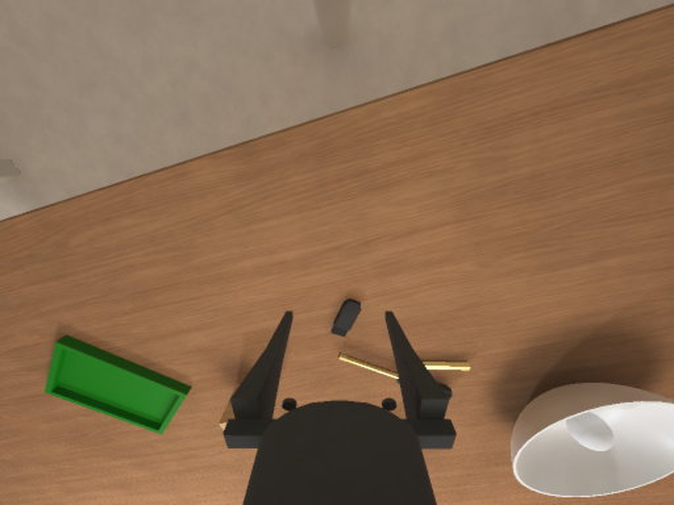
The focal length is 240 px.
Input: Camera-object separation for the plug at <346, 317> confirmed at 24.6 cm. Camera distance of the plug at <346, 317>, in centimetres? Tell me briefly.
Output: Depth: 24.6 cm.
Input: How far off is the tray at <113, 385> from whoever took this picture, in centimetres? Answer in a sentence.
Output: The depth is 31 cm.
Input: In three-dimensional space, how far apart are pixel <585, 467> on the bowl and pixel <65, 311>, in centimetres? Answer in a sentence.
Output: I get 66.4 cm.
